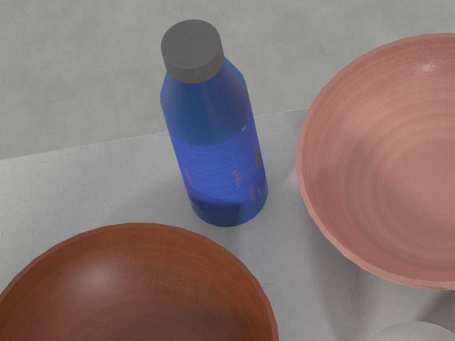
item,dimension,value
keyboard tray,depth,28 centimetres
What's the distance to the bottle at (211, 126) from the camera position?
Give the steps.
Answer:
Actual size ≈ 4.5 cm
Opposite edges: (169, 133), (252, 112)
Apparent size = √((252 - 169)² + (133 - 112)²) = 86 px
Focal length ≈ 1570 px
Depth = focal length · actual size / apparent size = 1570 · 4.5 / 86 = 82.2 cm
